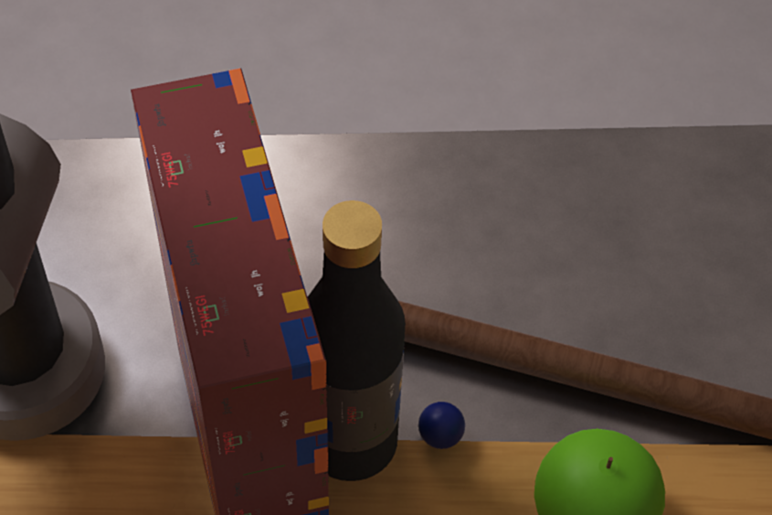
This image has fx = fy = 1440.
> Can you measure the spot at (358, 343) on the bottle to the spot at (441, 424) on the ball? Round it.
0.14m.
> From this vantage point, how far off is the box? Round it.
0.65m.
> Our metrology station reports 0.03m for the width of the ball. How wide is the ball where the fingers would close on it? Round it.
0.03m.
